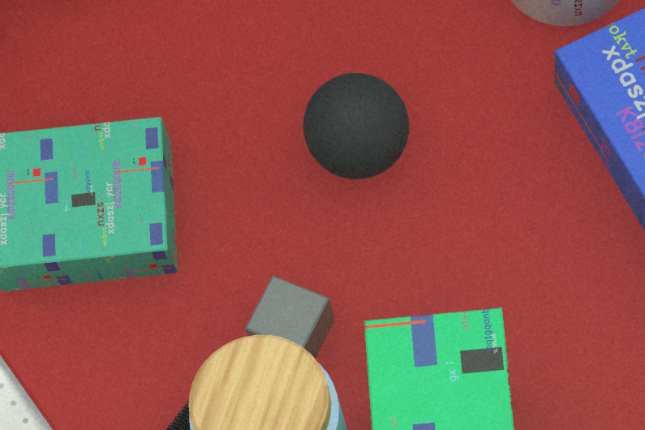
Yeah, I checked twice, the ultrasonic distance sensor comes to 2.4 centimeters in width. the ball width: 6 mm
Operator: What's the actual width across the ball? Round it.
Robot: I think there's been a mix-up: it looks like 6 centimeters, not 6 mm.
